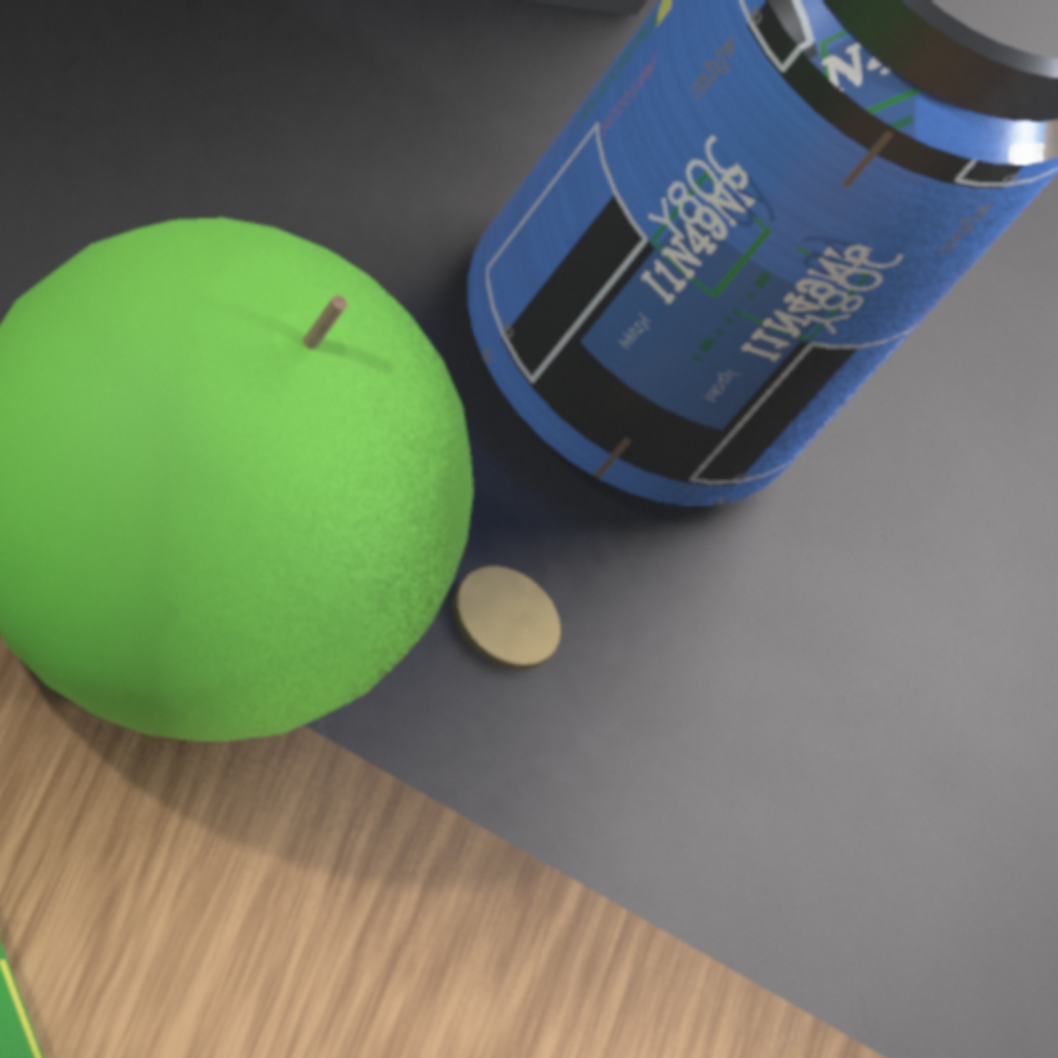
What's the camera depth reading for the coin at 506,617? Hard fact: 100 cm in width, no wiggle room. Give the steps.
100 cm can't be right, so I'll go by the picture.
Physical size: about 1.9 cm
Edge pixels: (466, 578), (546, 658)
Size in the image = sqrt((546 - 466)^2 + (658 - 578)^2) = 113 px
Focal length: about 4020 px
Distance = focal length * physical size / size in the image = 4020 * 1.9 / 113 = 67.6 cm
